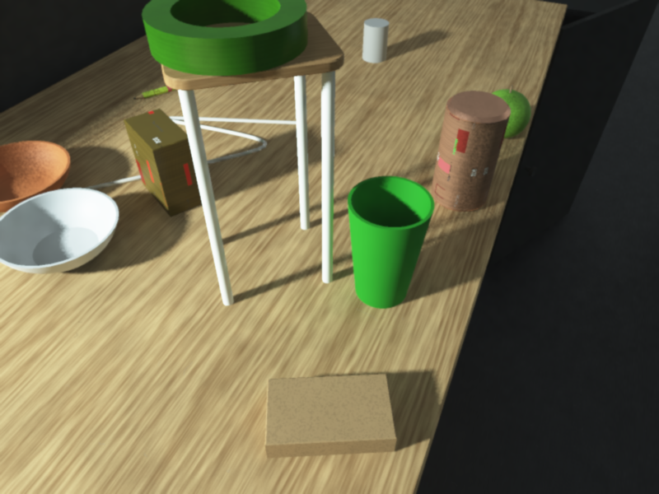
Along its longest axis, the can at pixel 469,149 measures 133 mm.
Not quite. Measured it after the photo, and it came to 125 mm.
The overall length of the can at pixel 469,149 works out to 125 mm.
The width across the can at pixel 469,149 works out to 60 mm.
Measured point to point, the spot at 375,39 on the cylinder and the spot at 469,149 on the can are 394 mm apart.
